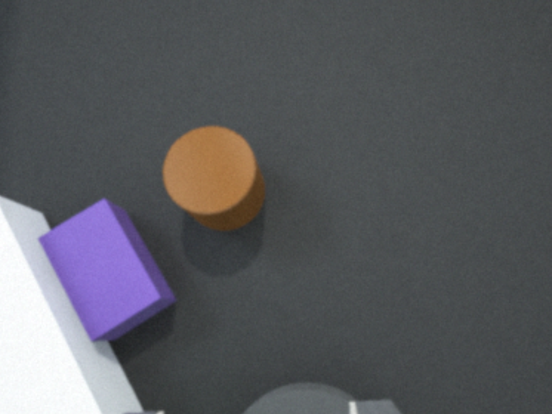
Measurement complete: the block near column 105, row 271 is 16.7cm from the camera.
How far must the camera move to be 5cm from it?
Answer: 11.7cm
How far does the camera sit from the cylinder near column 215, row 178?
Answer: 16.1cm
